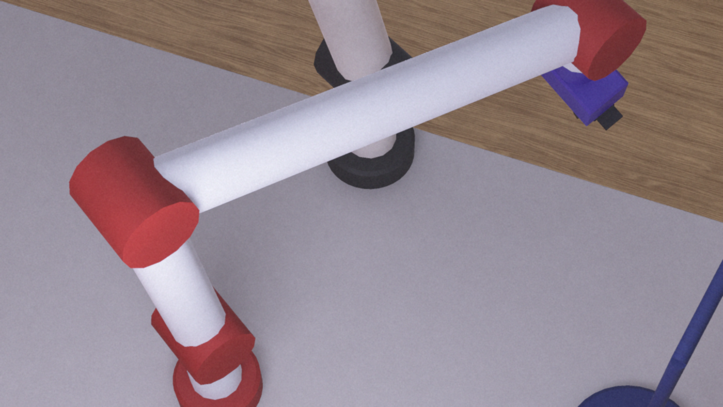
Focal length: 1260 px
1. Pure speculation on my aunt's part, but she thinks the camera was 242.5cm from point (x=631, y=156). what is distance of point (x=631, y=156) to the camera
roughly 226cm
